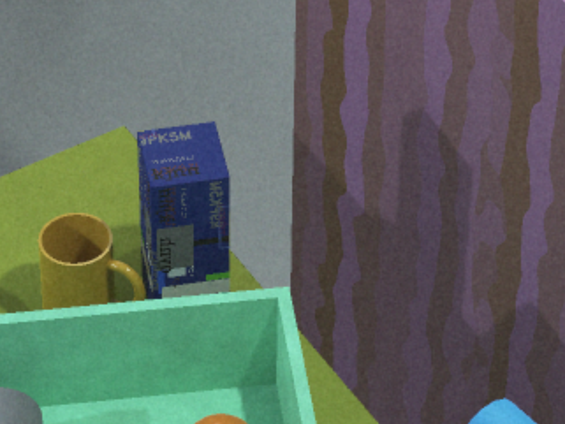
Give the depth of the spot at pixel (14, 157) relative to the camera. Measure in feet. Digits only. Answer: 14.1
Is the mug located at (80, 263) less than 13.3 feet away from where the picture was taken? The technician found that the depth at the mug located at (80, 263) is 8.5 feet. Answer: Yep
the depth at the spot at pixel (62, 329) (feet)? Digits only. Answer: 8
